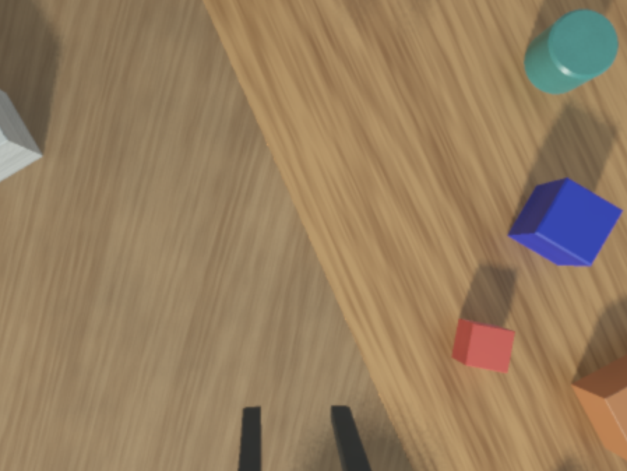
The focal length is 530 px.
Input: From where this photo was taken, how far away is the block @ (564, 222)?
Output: 23.9 cm
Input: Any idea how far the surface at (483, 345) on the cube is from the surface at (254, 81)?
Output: 16.2 cm
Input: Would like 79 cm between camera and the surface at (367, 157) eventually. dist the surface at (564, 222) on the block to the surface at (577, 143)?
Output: 5.4 cm
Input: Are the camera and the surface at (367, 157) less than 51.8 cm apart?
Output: yes
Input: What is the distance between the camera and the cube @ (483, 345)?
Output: 24.4 cm
